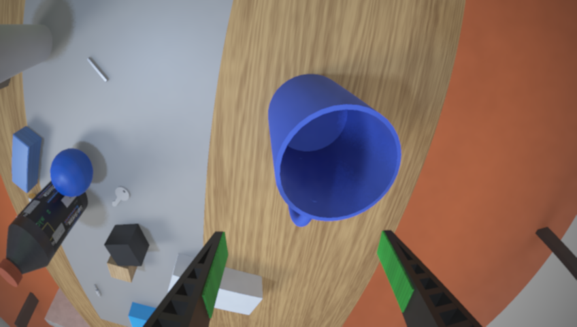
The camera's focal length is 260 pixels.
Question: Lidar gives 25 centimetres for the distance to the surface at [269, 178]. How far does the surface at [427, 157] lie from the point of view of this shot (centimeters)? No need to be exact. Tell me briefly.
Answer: 94 centimetres from the camera.

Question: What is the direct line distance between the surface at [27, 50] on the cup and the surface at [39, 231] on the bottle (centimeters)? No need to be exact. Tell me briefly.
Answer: 16 centimetres

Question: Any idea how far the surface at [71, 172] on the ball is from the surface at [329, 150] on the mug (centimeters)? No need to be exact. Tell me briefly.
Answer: 24 centimetres

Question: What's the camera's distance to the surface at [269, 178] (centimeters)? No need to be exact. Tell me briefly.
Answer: You said it's 25 centimetres.

